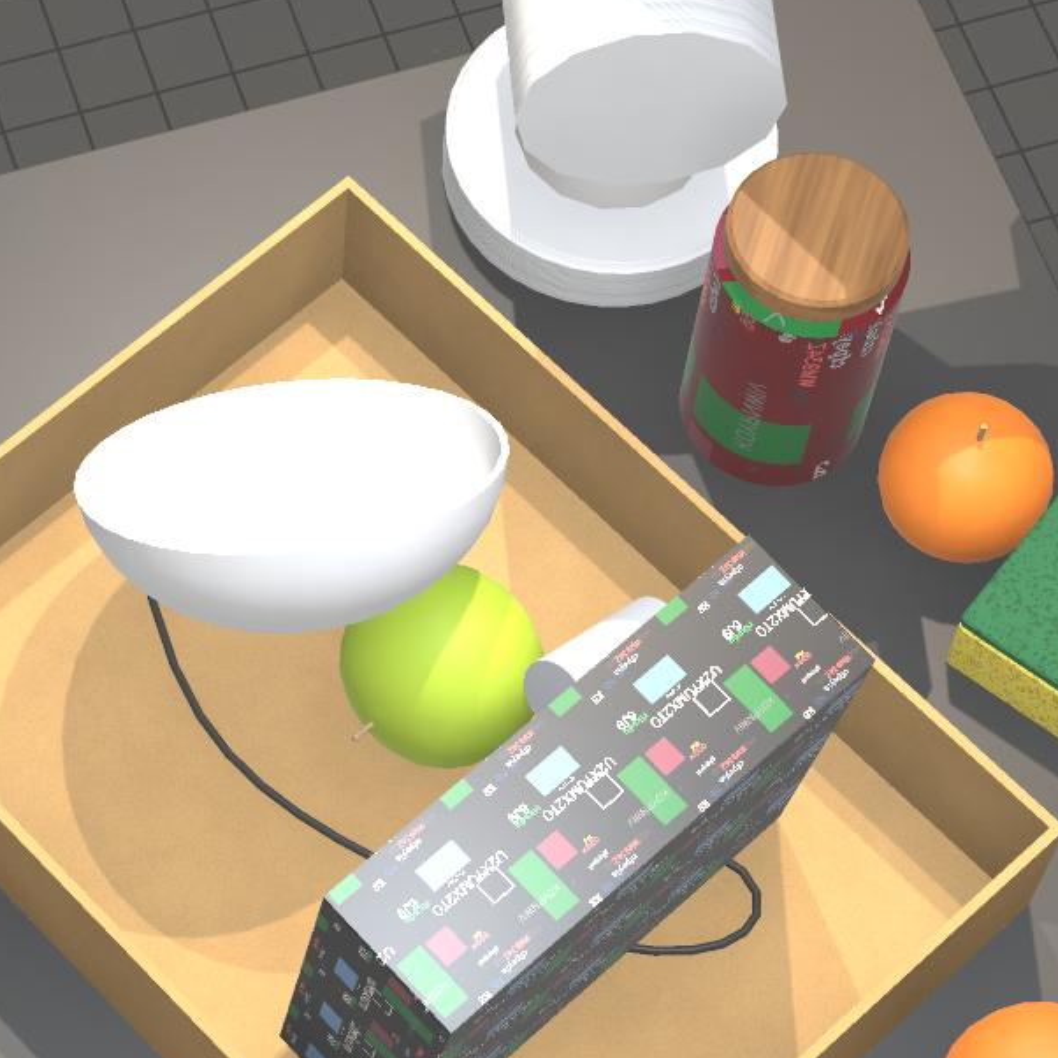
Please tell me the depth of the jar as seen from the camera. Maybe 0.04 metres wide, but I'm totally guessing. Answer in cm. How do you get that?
Real size ≈ 7.5 cm
Edges: (702, 298), (889, 340)
Apparent size = √((889 - 702)² + (340 - 298)²) = 192 px
Focal length ≈ 3970 px
Distance = focal length · real size / apparent size = 3970 · 7.5 / 192 = 155.1 cm
